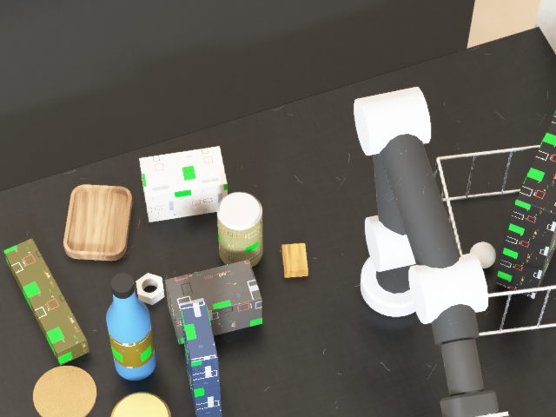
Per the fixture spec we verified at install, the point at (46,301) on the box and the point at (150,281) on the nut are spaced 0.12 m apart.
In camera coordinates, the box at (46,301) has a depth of 1.68 m.
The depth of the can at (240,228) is 1.66 m.
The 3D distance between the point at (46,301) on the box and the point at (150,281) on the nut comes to 0.12 m.
